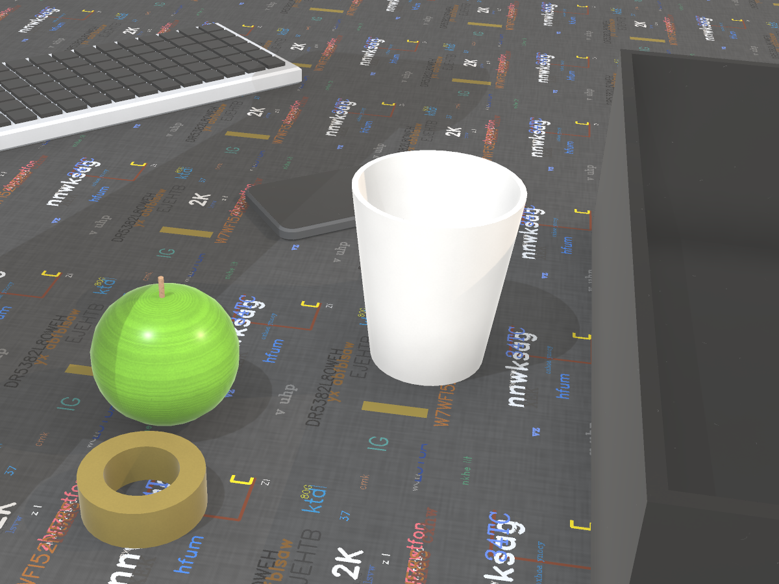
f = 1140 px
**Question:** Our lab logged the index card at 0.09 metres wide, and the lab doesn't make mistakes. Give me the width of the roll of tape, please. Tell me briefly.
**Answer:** Around 0.052 metres, I'd say.

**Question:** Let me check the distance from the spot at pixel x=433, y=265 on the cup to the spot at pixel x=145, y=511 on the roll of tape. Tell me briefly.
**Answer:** Around 0.17 metres.

